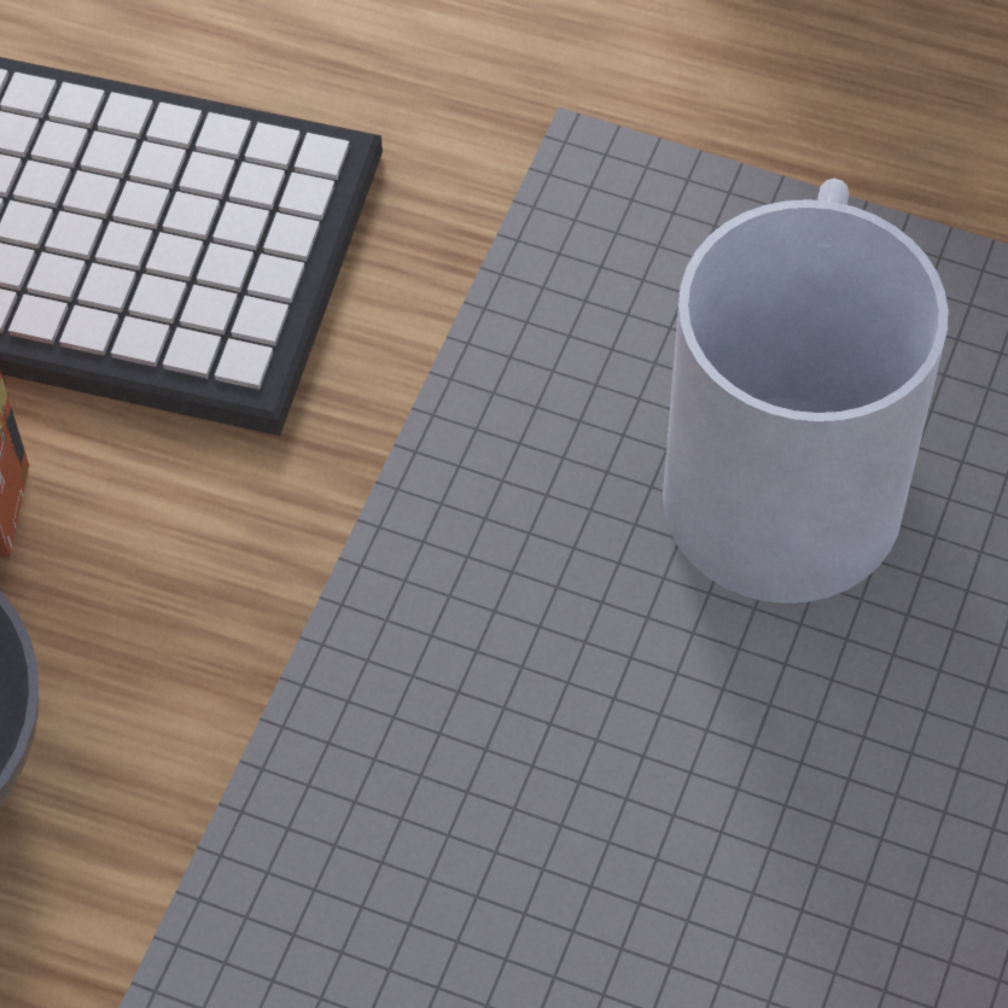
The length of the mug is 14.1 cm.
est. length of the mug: 14.1 cm.
